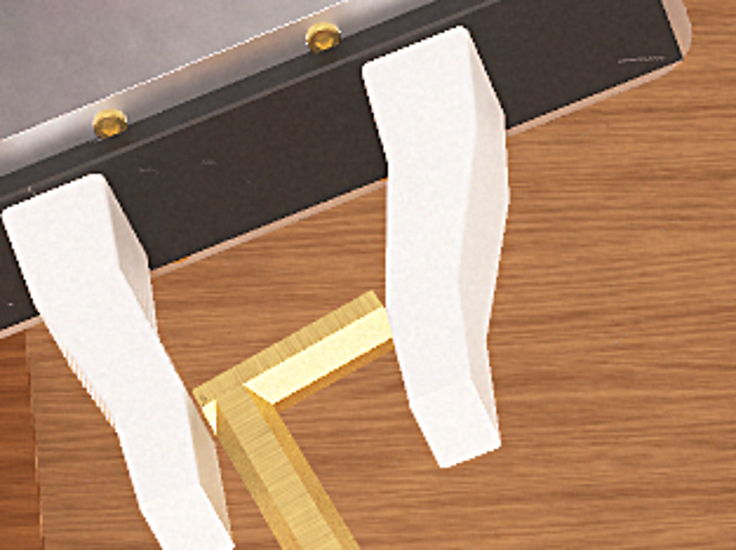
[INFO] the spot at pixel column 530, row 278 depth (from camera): 1.769 m
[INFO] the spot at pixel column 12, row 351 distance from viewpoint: 1.519 m
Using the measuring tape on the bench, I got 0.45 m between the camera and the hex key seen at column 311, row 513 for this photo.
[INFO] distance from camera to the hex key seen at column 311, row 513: 0.45 m
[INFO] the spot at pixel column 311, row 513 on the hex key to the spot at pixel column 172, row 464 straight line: 0.025 m
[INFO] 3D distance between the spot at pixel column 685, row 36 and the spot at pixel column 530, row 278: 1.396 m
